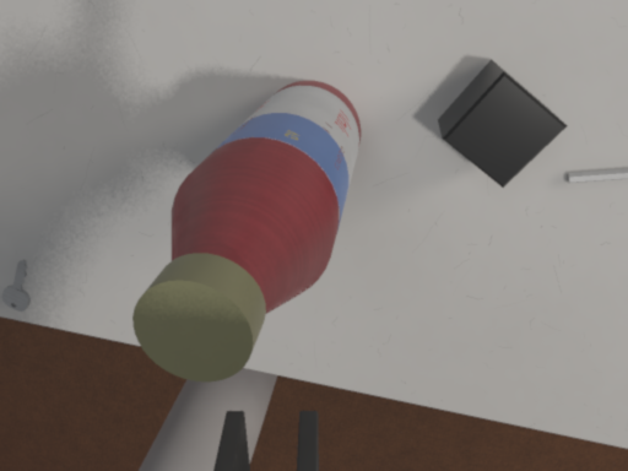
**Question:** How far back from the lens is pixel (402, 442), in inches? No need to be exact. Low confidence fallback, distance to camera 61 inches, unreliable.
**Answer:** approximately 52 inches

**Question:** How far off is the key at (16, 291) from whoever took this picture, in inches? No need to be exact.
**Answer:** approximately 14 inches

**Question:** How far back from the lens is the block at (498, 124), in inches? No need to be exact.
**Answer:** approximately 9 inches

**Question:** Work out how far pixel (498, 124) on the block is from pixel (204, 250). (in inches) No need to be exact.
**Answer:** approximately 6 inches

